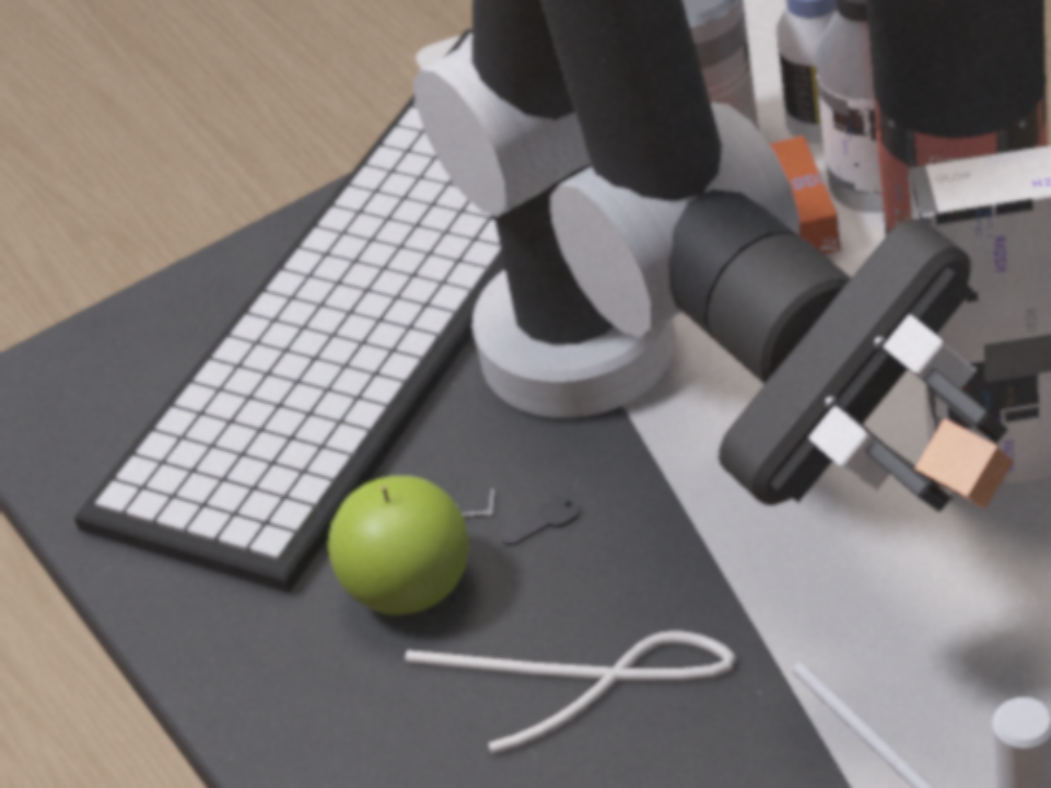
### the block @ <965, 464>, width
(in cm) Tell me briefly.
Probably around 3.4 centimetres.

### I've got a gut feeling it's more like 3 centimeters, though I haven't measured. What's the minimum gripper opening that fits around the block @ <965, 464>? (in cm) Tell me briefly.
The block @ <965, 464>: about 3.4 centimetres.

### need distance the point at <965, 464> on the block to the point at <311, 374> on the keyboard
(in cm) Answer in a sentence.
That's roughly 45.6 centimetres.

